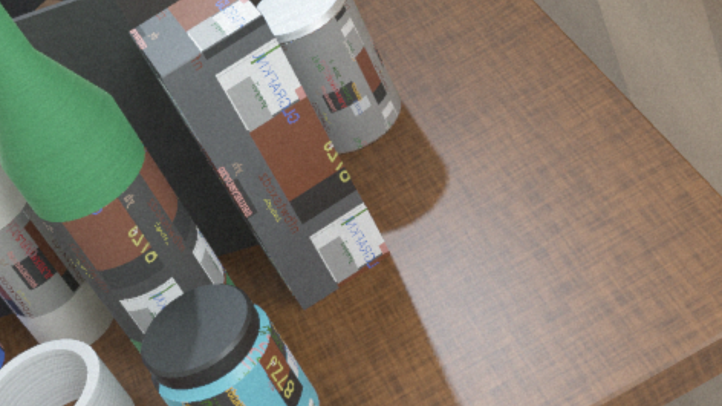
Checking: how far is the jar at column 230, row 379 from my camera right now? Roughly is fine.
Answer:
Maybe 0.81 meters.
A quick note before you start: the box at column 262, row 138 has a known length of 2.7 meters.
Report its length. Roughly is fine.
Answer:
That 2.7 meters doesn't fit this picture. I'd estimate 0.21 meters.
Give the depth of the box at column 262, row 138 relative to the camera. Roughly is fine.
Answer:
It's about 0.87 meters away.
